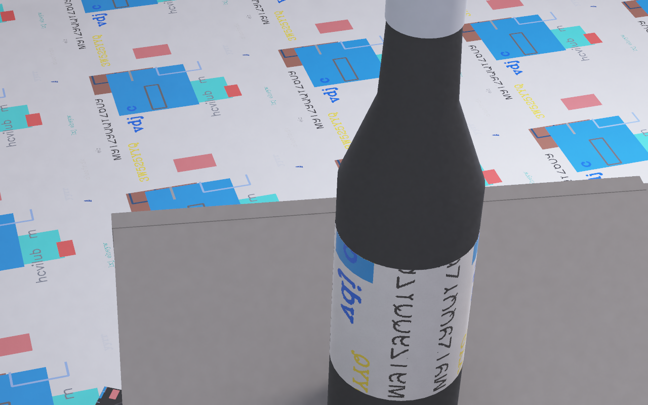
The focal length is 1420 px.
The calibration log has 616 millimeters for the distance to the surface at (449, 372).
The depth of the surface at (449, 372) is 616 millimeters.
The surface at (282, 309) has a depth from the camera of 715 millimeters.
